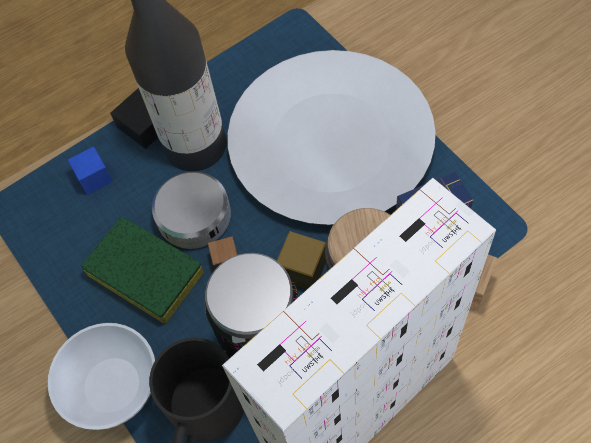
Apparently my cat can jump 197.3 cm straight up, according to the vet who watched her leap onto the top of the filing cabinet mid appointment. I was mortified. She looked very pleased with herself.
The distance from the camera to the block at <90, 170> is 92.7 cm.
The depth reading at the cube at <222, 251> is 87.5 cm.
